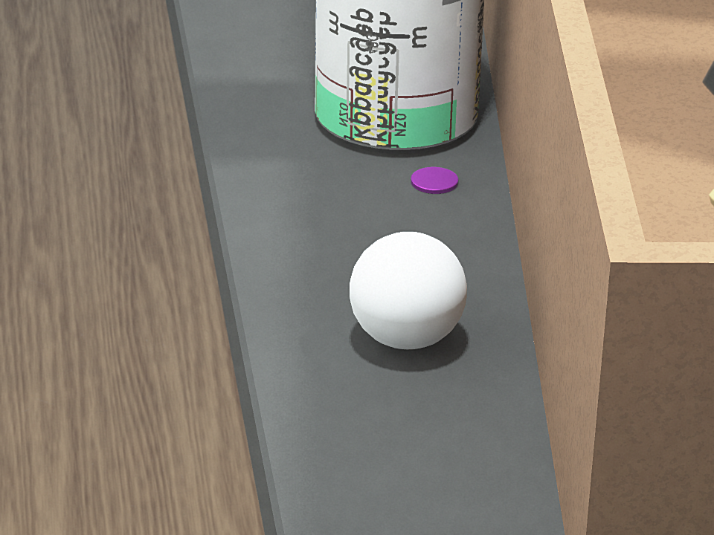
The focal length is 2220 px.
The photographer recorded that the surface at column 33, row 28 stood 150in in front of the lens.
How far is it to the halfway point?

It works out to 75in.

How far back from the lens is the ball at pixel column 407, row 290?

It's 35.6in away.

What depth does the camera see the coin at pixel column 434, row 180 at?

That's 41.6in.

